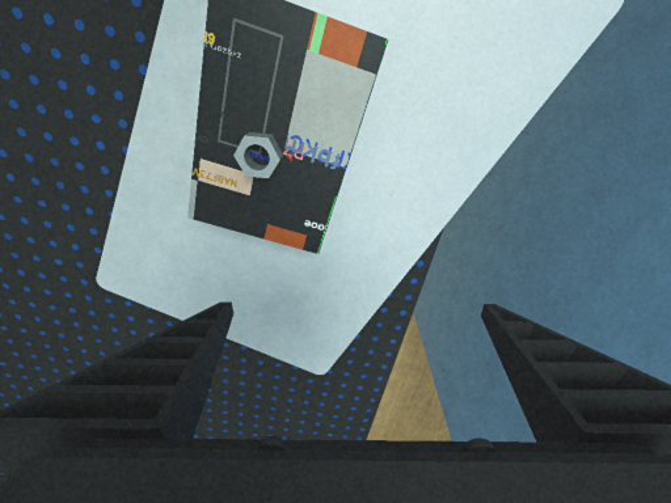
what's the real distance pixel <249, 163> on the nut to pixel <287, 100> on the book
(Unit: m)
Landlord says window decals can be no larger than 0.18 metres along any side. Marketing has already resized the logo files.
0.058 metres
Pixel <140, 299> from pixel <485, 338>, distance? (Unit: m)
0.771 metres
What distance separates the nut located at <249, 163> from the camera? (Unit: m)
0.268 metres
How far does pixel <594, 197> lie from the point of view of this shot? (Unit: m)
0.561 metres
